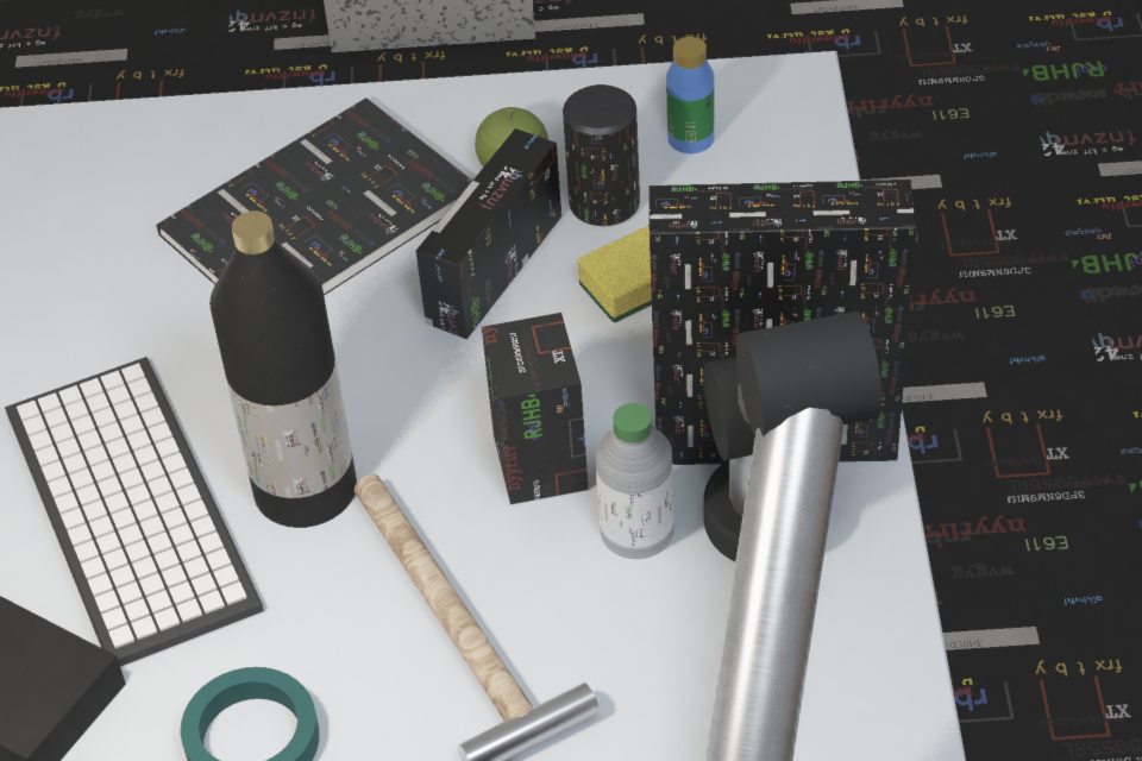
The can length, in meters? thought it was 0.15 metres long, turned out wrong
around 0.13 metres
